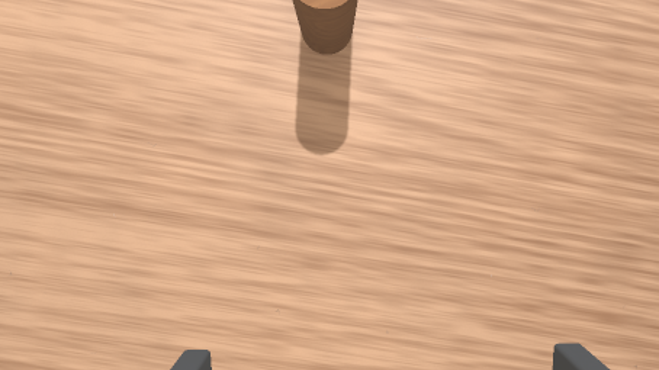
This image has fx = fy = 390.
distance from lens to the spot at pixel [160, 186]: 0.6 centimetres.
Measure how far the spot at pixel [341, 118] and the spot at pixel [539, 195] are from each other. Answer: 13.9 centimetres
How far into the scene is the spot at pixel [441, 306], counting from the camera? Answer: 26.3 centimetres
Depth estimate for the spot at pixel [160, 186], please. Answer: It looks closer to 25.8 centimetres, so I'd double-check that 0.6 centimetres.
